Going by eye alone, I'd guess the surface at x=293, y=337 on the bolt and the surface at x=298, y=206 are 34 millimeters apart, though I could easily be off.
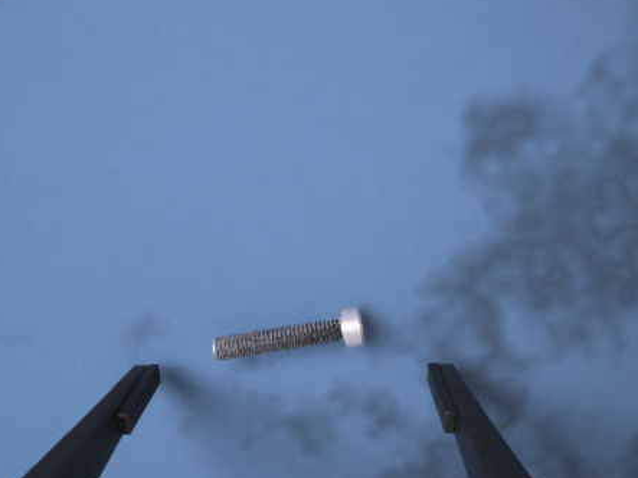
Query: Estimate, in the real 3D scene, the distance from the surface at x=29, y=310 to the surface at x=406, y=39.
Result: My estimate is 112 millimeters.
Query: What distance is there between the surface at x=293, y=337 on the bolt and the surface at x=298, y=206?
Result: They're about 31 millimeters apart.
